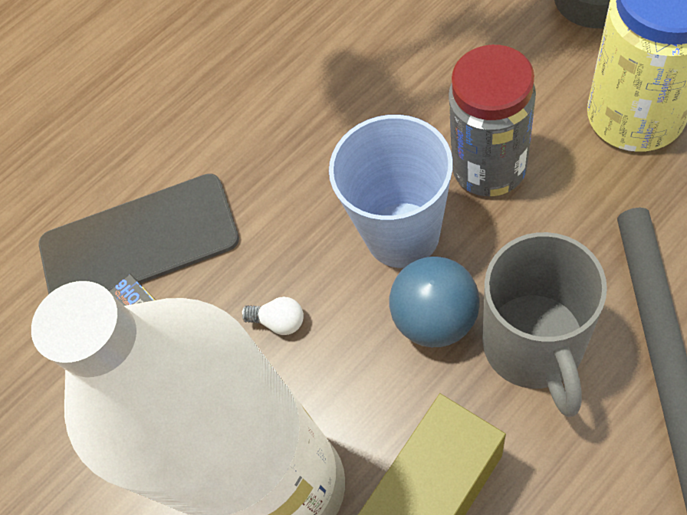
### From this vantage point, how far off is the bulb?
It's 0.562 meters away.

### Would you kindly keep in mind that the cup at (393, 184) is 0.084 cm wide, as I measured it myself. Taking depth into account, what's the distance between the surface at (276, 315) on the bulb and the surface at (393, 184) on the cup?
Roughly 0.141 meters.

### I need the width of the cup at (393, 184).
About 0.084 meters, going by the photo. Is 0.084 cm a typo?

